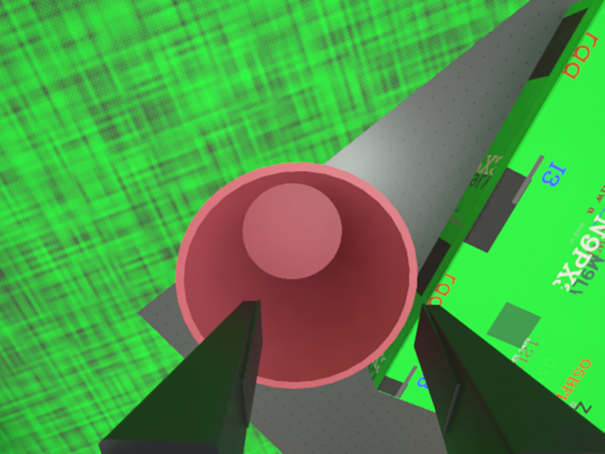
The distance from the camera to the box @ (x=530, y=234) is 191 mm.
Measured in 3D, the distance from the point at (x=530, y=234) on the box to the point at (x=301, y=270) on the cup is 128 mm.
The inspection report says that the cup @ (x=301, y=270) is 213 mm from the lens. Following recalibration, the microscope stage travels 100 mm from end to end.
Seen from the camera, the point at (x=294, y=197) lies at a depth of 202 mm.
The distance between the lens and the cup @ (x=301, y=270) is 213 mm.
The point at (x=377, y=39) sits 189 mm from the camera.
